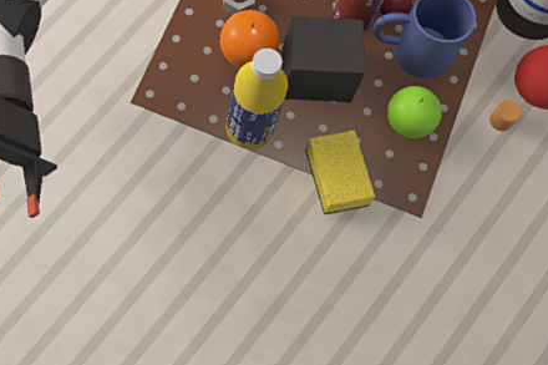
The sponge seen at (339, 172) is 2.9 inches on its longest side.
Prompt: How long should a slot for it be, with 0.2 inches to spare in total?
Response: That would be 3.1 inches.

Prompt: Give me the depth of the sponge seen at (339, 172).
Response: That's 36 inches.

